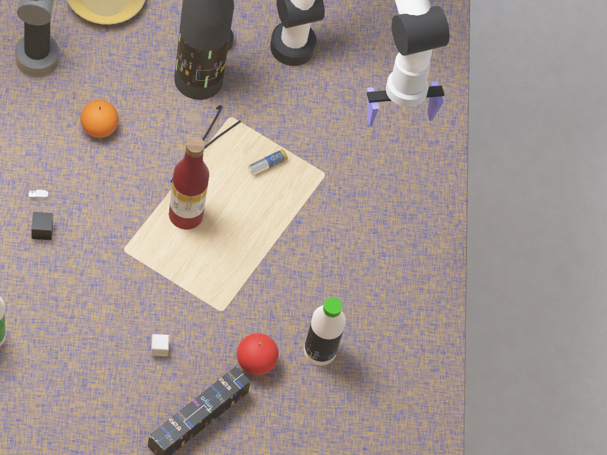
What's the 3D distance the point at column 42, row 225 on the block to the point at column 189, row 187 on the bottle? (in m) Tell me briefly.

Looks like 0.27 m.

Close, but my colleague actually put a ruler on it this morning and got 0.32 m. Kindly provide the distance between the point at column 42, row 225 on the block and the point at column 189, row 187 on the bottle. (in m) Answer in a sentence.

I get 0.32 m.

